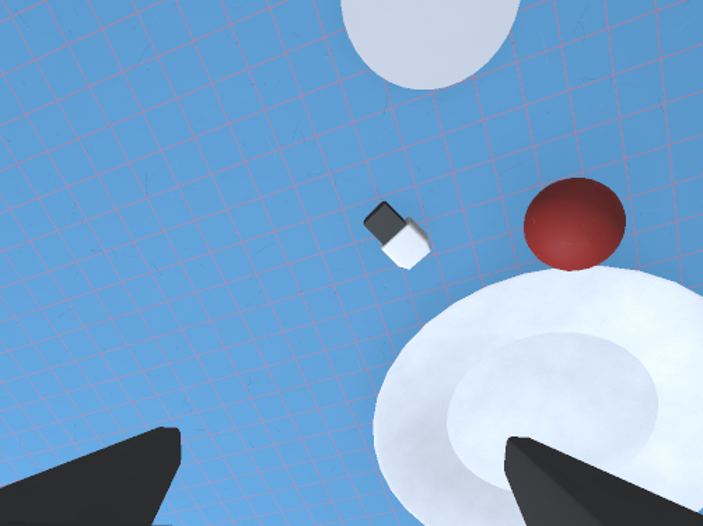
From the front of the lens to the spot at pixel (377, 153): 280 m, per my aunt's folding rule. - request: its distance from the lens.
It looks closer to 284 millimeters, so I'd double-check that 280 m.

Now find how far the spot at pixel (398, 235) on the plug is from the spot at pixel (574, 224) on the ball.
about 92 millimeters

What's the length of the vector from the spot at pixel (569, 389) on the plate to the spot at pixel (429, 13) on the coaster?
about 245 millimeters

